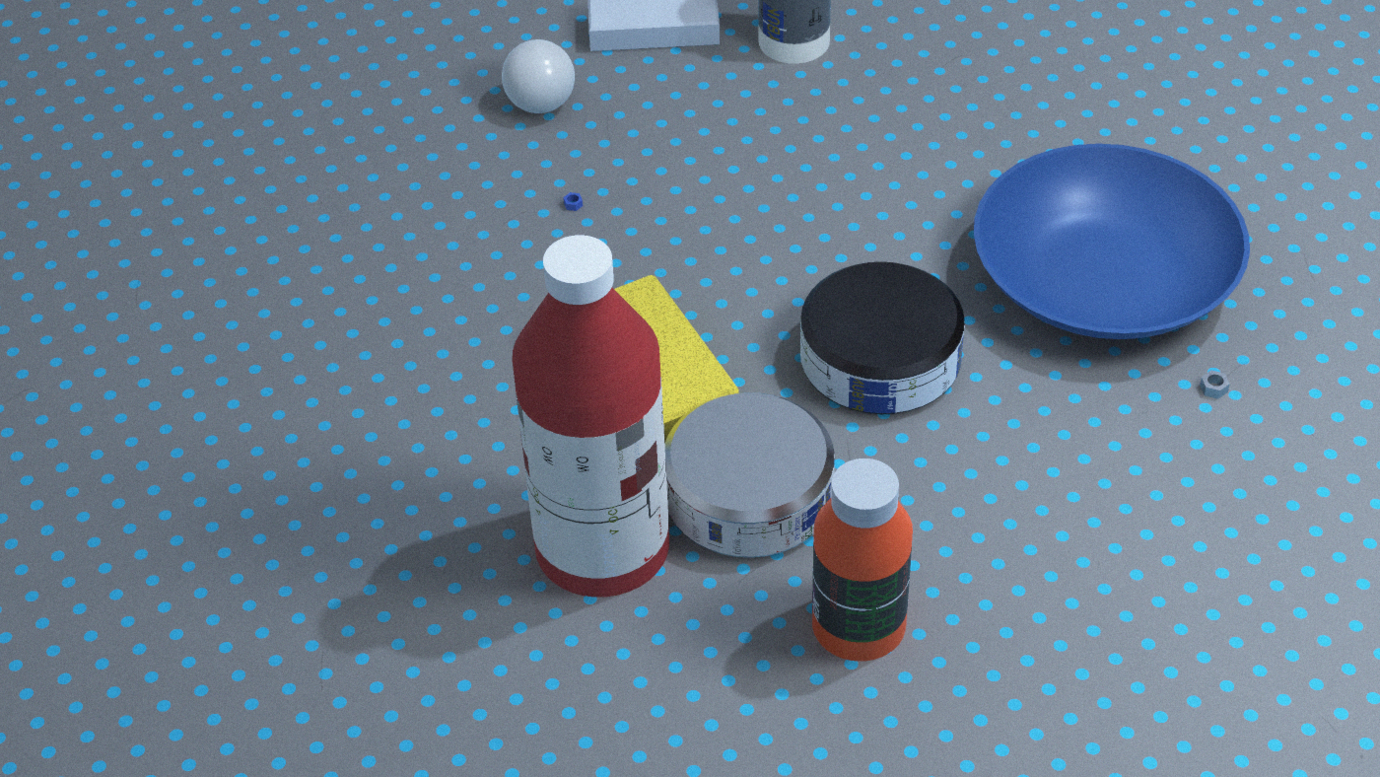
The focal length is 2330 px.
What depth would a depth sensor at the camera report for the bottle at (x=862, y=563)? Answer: 1050 millimeters
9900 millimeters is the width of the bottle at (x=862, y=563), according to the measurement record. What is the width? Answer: 9900 millimeters can't be right. It looks like about 44 millimeters.
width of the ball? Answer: 42 millimeters
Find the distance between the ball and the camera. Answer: 1346 millimeters
